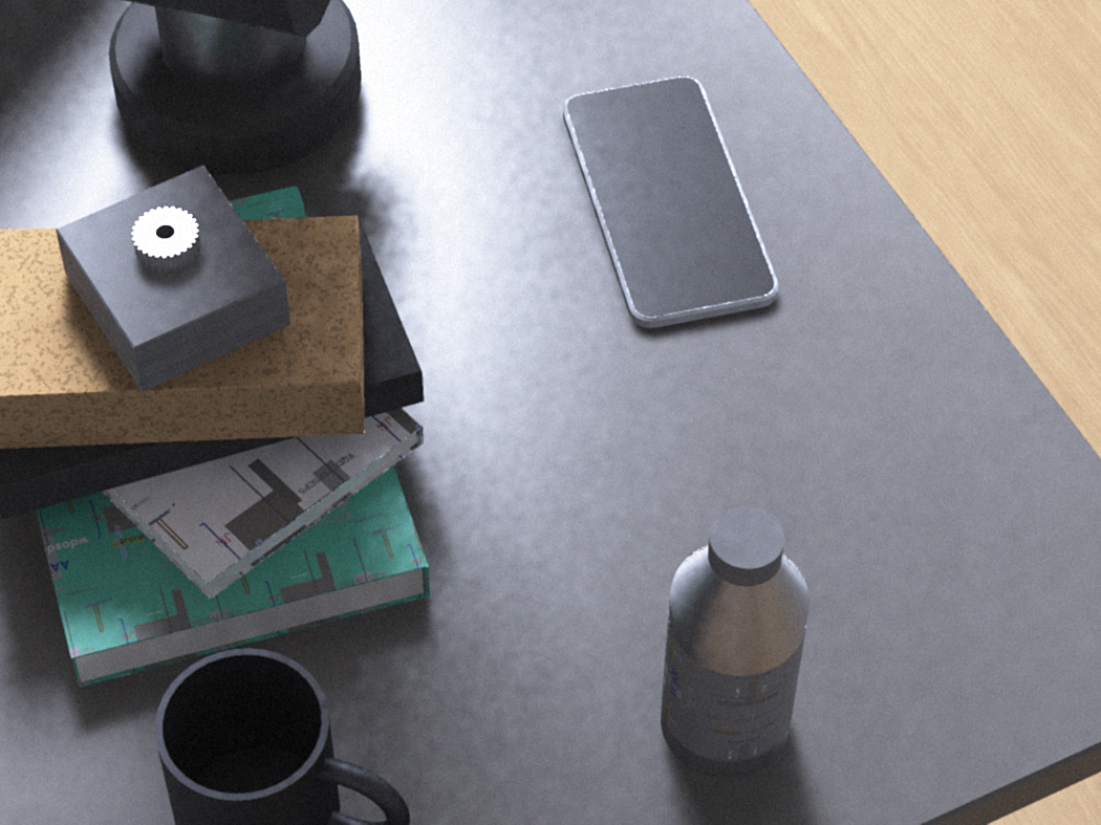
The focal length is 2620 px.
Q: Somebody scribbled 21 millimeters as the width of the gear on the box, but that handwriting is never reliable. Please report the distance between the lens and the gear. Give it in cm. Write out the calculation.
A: Actual size ≈ 2.9 cm
Opposite edges: (133, 244), (198, 234)
Size in the image = sqrt((198 - 133)^2 + (244 - 234)^2) = 66 px
Depth = focal length * actual size / size in the image = 2620 * 2.9 / 66 = 115.1 cm
